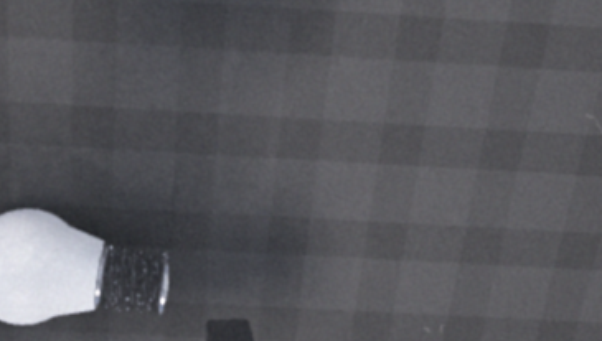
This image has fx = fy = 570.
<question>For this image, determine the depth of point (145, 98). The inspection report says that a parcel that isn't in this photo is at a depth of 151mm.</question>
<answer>140mm</answer>
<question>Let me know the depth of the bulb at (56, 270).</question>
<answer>121mm</answer>
